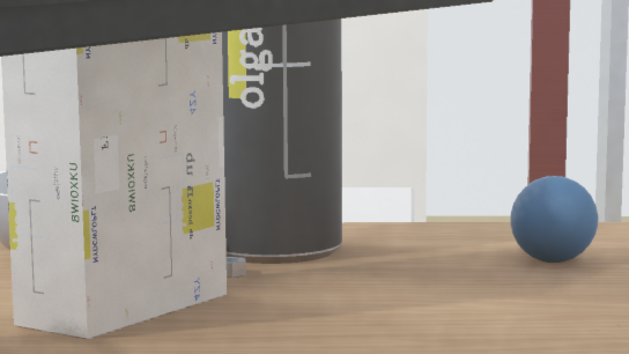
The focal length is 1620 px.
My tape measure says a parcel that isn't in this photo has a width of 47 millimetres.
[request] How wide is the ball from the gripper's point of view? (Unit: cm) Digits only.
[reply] 3.8
